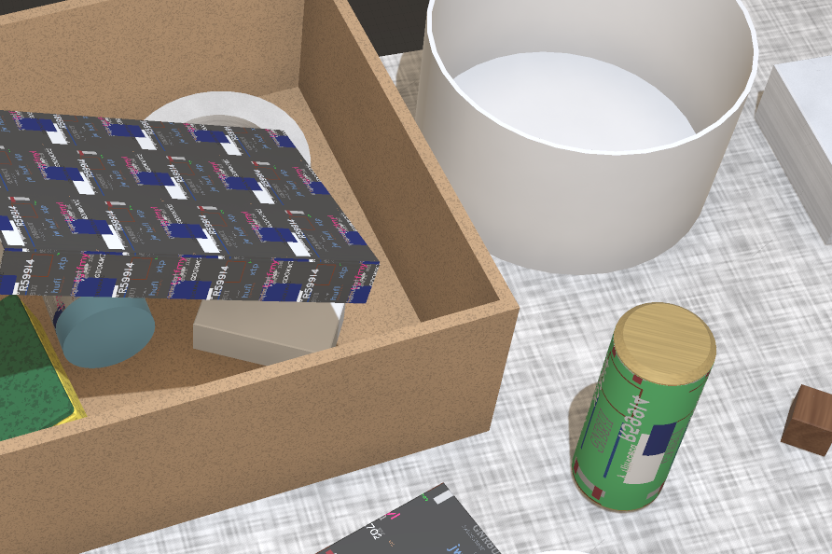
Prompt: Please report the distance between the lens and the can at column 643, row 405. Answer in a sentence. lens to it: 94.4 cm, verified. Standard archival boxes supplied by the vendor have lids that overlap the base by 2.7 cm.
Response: The can at column 643, row 405 is at a depth of 94.4 cm.

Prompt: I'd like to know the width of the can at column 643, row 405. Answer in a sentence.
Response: For the can at column 643, row 405, the width is 5.2 cm.

